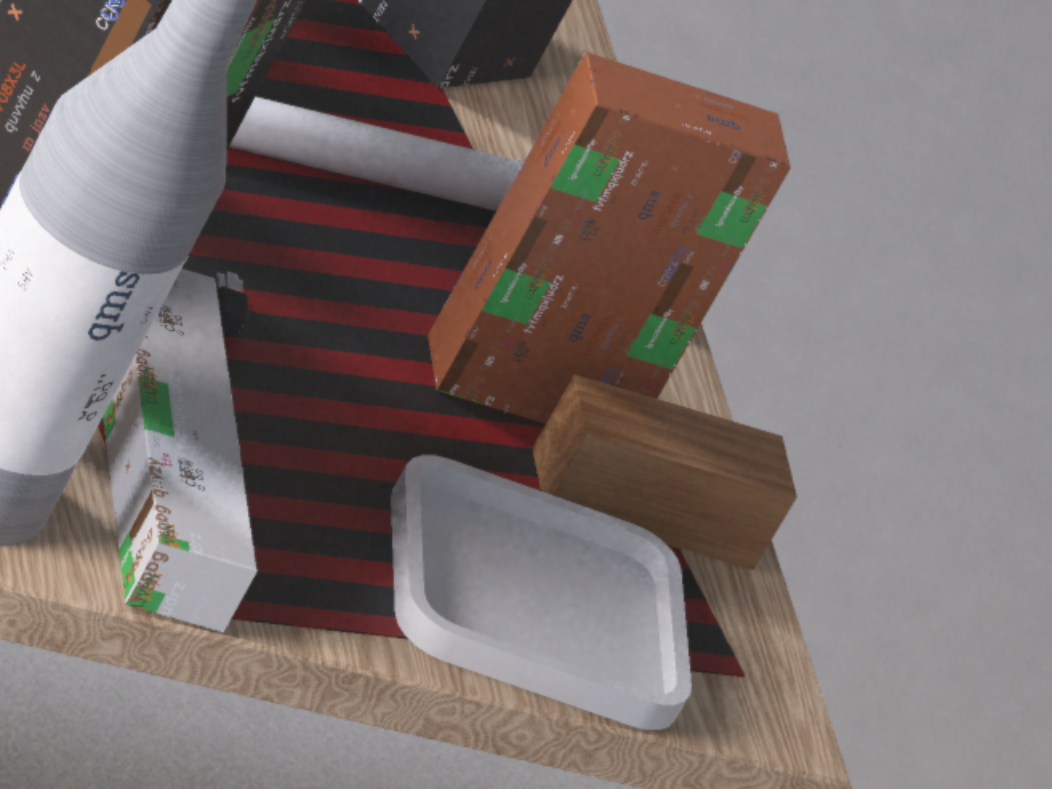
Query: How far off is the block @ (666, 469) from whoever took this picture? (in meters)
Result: 3.38
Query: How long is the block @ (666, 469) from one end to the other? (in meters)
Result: 0.11
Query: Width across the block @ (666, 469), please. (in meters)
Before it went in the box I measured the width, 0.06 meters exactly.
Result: 0.06
